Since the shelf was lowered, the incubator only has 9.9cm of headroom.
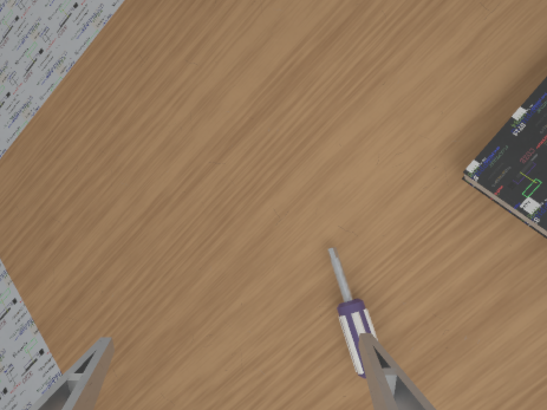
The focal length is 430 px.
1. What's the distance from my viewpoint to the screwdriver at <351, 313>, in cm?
36.8cm
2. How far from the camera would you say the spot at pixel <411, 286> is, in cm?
37.7cm
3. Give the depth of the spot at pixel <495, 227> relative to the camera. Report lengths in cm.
35.8cm
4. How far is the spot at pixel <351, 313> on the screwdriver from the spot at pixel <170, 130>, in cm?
27.8cm
